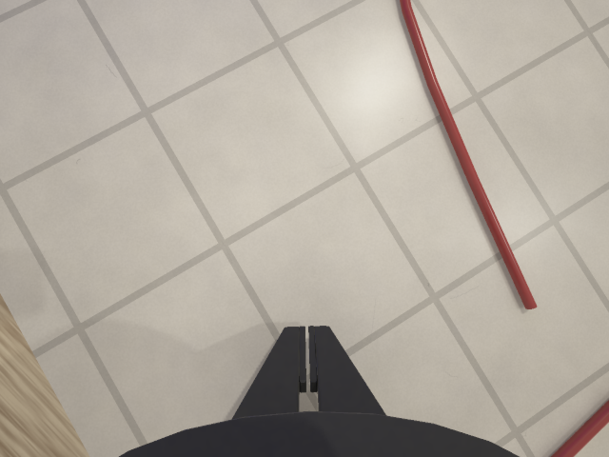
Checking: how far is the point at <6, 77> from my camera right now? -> 4.3 inches
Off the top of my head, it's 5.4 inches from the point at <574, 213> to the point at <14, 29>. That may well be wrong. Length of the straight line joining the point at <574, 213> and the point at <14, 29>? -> 9.2 inches
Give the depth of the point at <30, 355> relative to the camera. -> 4.1 inches
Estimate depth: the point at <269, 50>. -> 4.6 inches
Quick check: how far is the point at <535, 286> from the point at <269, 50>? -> 5.6 inches
